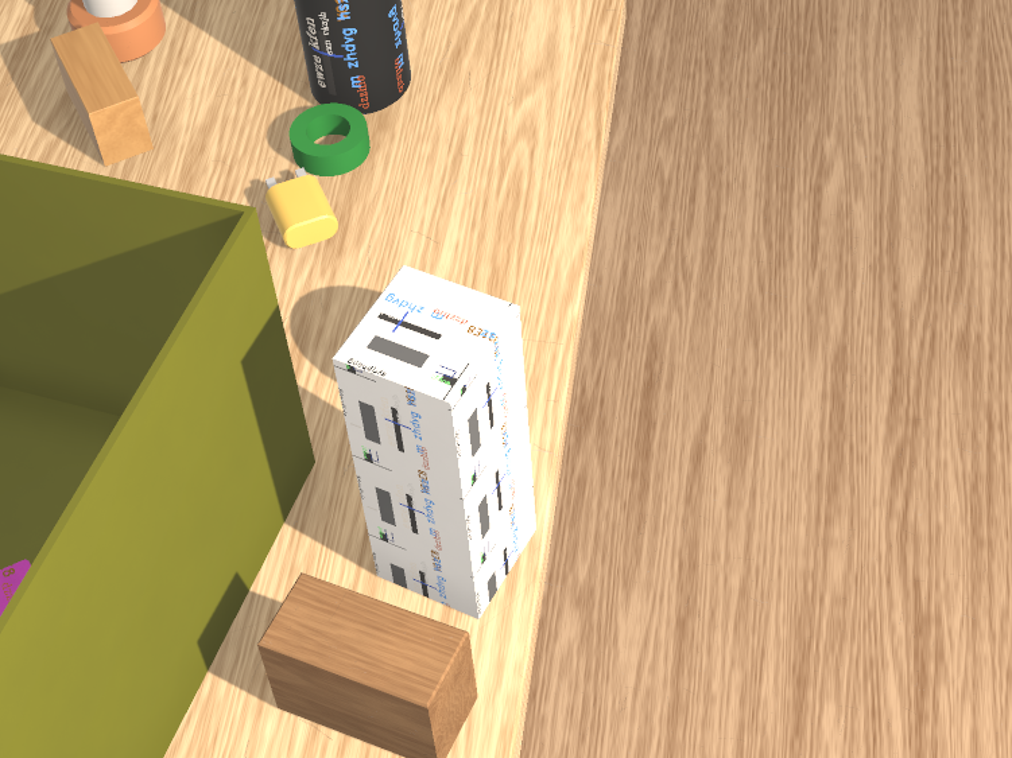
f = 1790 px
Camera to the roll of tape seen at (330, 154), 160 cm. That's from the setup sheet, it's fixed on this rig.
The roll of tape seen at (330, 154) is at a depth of 160 cm.
